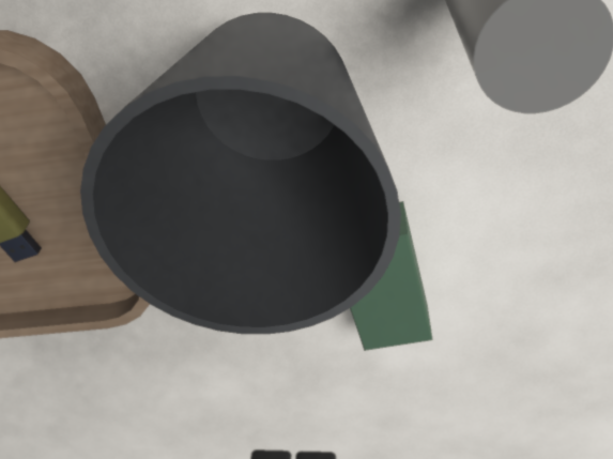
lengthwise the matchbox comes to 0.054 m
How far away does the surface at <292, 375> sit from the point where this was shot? Approximately 0.306 m.
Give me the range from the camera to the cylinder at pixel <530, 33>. It's 0.115 m away.
